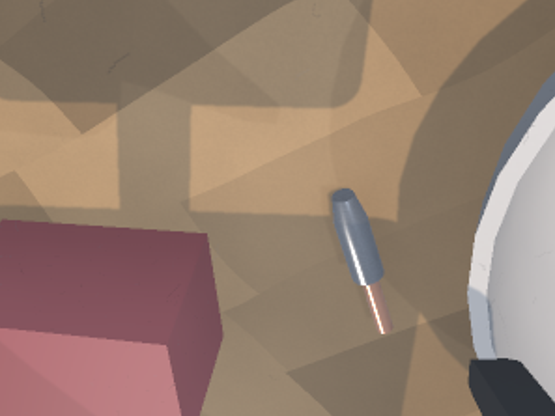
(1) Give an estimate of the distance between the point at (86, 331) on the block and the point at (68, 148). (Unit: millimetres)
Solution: 43 mm
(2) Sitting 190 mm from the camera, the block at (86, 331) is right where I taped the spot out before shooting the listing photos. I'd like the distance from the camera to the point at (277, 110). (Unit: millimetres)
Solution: 186 mm
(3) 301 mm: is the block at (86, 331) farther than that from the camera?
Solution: no
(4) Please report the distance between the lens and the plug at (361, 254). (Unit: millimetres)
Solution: 198 mm
